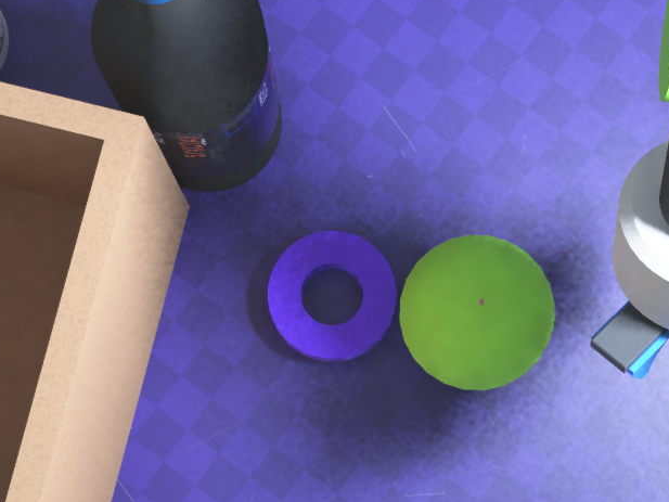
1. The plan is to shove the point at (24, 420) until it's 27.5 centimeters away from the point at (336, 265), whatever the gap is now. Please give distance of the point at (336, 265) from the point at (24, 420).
about 17.9 centimeters
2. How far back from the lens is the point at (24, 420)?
about 105.4 centimeters
